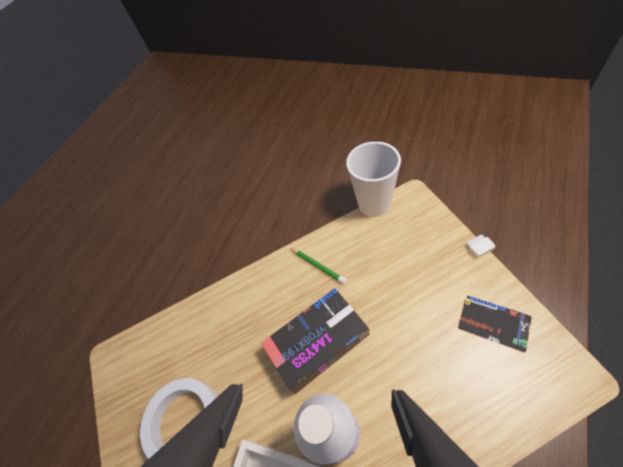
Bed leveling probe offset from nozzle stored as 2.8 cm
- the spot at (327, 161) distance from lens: 69 cm
